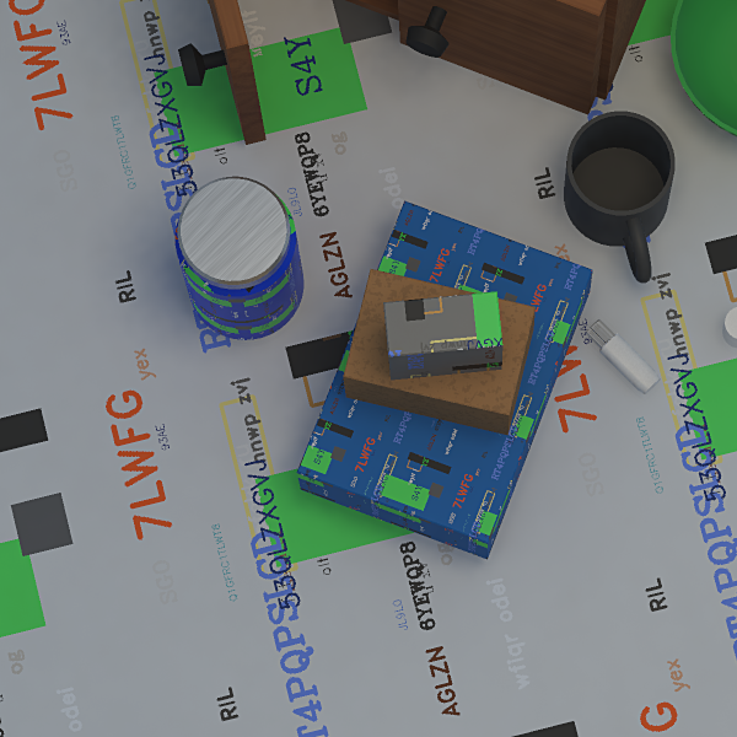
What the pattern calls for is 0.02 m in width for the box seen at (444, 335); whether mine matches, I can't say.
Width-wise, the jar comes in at 0.07 m.
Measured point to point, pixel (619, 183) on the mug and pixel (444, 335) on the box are 0.26 m apart.
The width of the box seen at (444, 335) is 0.07 m.
